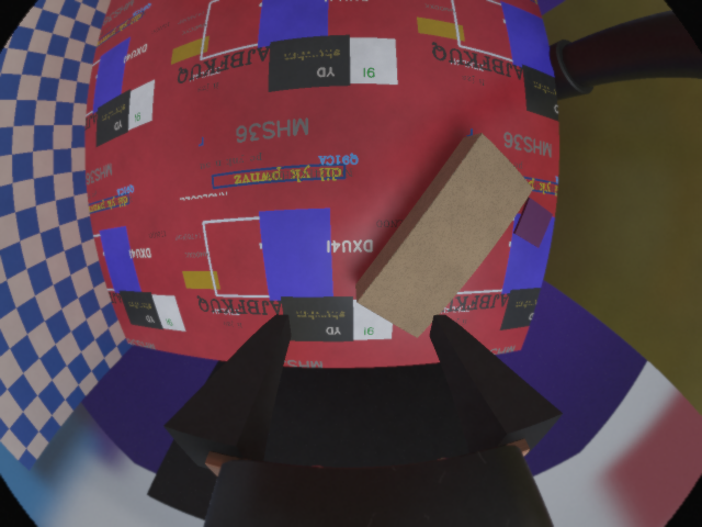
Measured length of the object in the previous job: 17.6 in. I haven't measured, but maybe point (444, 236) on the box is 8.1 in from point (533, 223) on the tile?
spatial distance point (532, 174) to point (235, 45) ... 16.1 in
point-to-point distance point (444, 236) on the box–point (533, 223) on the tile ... 6.2 in
